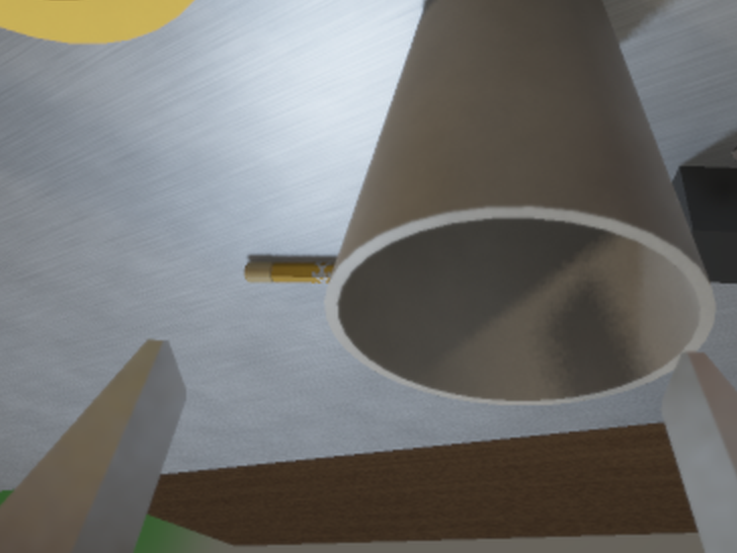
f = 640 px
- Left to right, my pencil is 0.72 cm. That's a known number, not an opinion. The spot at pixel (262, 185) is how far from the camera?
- about 28.7 cm
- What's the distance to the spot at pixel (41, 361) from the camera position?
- about 48.2 cm
